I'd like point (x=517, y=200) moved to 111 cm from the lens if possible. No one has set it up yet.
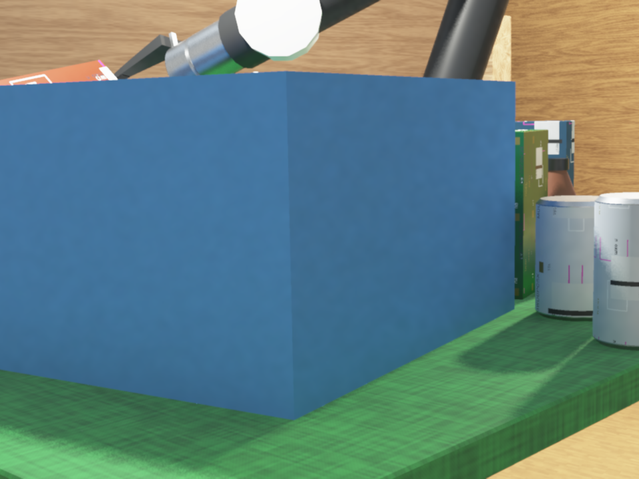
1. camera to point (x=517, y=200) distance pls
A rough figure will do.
The depth is 101 cm.
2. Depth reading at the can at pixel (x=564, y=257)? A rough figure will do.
I'd say 90 cm.
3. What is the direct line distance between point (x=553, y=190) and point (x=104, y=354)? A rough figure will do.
It comes to 60 cm.
